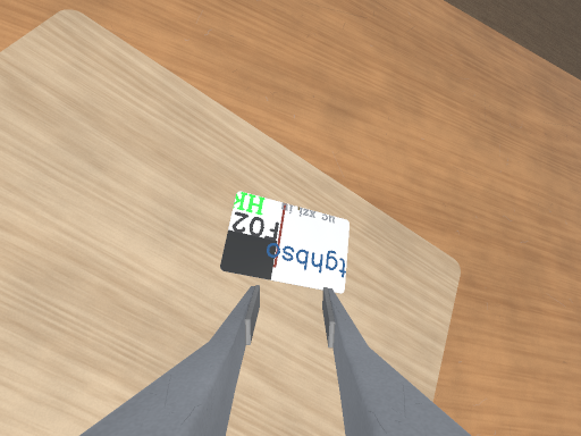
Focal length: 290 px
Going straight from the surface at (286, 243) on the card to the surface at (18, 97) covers 178 mm.
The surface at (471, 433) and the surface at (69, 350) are 258 mm apart.
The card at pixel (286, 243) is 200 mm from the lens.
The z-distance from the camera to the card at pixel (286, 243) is 200 mm.
